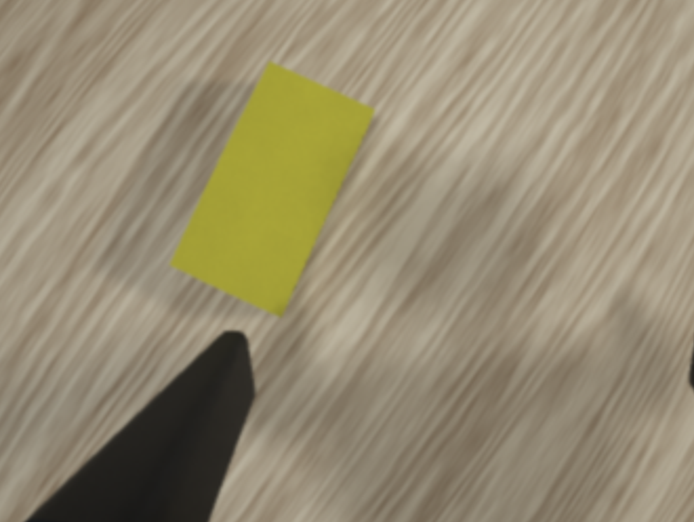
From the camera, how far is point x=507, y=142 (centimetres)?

22 cm

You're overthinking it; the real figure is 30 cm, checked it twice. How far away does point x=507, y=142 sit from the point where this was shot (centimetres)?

30 cm

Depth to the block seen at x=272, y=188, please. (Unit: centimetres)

26 cm

